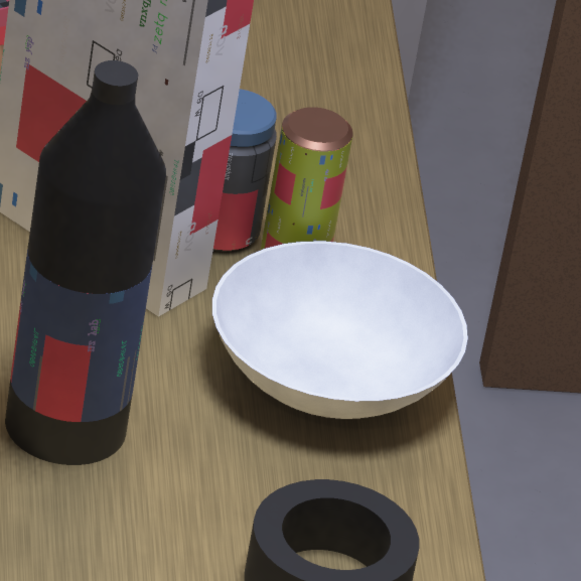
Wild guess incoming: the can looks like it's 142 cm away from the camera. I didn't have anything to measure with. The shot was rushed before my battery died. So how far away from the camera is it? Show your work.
Physical size: about 10.2 cm
Opposite edges: (297, 242), (321, 108)
Size in pixels = sqrt((321 - 297)^2 + (242 - 108)^2) = 136 px
Focal length: about 4660 px
Distance from the camera = focal length * physical size / size in pixels = 4660 * 10.2 / 136 = 349.5 cm
